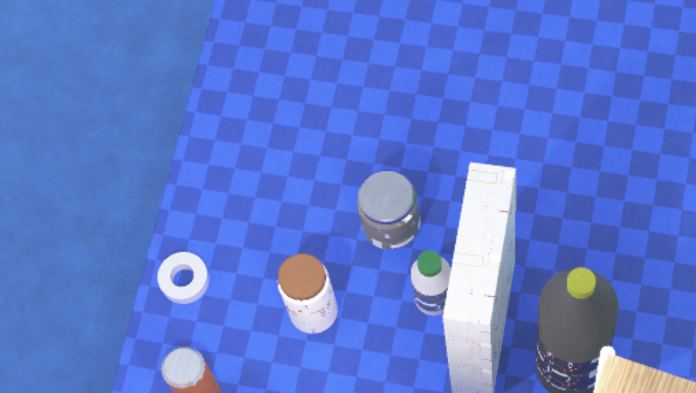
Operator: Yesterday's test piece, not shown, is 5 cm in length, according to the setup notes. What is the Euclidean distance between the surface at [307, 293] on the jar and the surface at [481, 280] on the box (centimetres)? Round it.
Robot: Roughly 27 cm.
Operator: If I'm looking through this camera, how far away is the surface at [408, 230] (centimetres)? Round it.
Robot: Roughly 206 cm.
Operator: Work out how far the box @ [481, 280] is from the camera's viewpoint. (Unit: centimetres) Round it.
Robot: Roughly 176 cm.
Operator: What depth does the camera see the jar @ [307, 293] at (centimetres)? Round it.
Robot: Roughly 194 cm.
